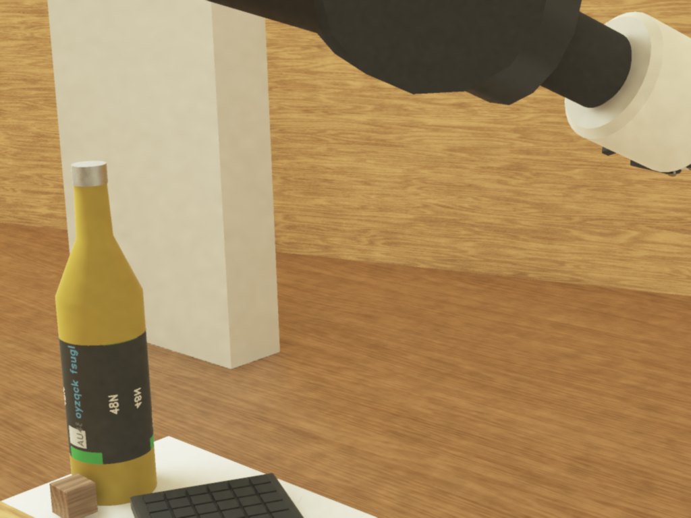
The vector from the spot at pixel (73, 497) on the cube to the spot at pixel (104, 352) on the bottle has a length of 128 millimeters.
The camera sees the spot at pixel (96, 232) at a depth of 1035 millimeters.
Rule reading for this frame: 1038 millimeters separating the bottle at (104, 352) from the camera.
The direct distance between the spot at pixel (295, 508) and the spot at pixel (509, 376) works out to 2185 millimeters.
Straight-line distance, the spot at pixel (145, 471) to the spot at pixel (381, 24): 672 millimeters.
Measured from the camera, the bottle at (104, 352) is 1038 millimeters away.
